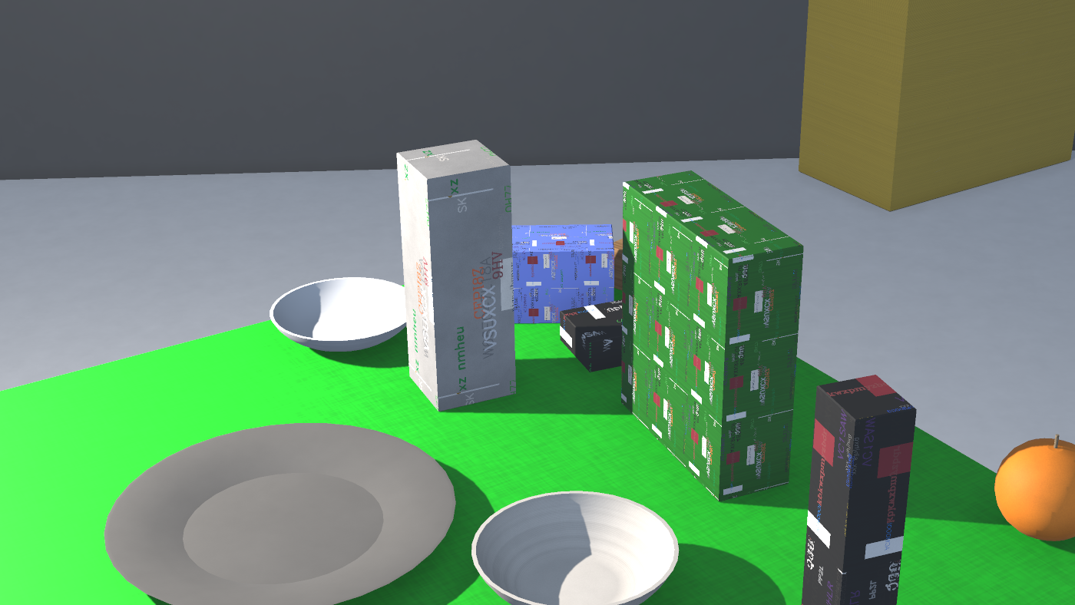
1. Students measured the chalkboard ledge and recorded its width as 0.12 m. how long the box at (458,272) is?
About 0.22 m.
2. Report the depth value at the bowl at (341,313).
About 1.43 m.
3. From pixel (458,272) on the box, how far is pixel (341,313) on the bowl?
About 0.24 m.
